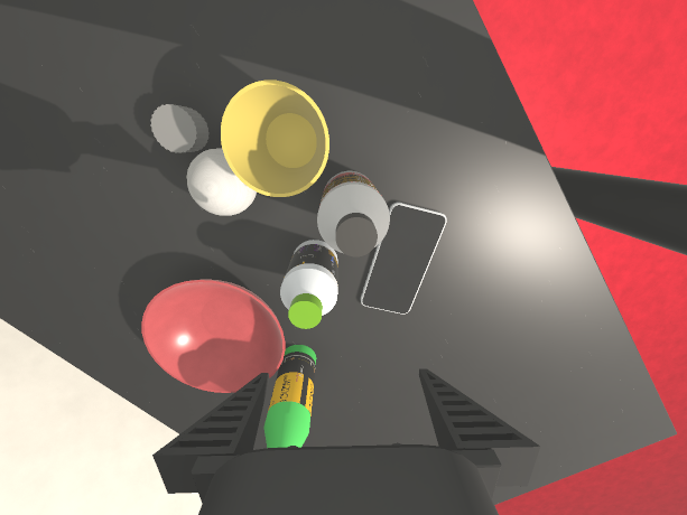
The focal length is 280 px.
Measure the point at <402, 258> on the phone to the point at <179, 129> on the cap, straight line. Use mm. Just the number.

277

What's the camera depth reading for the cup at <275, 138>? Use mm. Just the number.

294

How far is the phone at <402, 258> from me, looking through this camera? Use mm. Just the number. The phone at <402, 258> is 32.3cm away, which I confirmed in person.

323

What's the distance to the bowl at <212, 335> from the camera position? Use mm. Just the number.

367

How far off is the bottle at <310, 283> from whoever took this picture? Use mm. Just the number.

242

